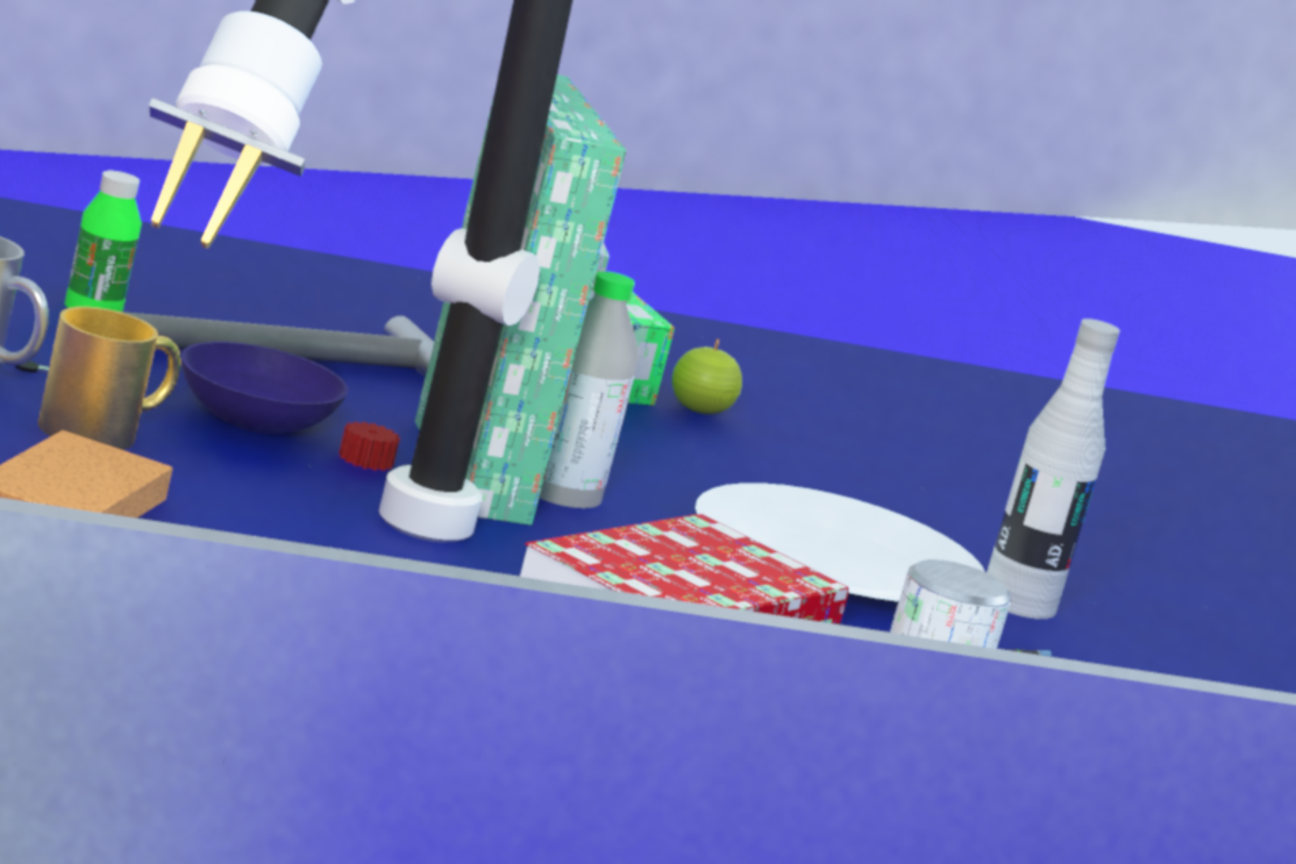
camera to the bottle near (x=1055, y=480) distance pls approx. 3 m
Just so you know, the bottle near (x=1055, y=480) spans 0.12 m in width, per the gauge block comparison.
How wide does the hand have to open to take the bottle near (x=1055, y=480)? 0.12 m
